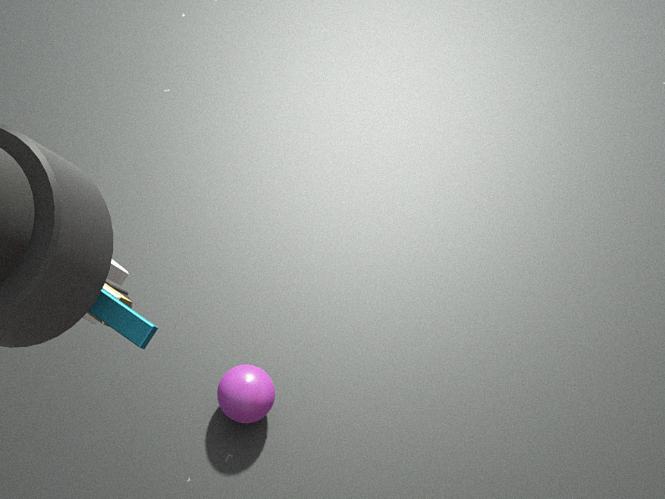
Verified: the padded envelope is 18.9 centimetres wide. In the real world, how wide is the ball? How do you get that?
Depth ≈ 87.8 cm
Edges: (217, 394), (274, 394)
Size in the image = 274 − 217 = 57 px
Focal length ≈ 1810 px
Actual size = depth × size in the image / focal length = 87.8 × 57 / 1810 = 2.8 cm
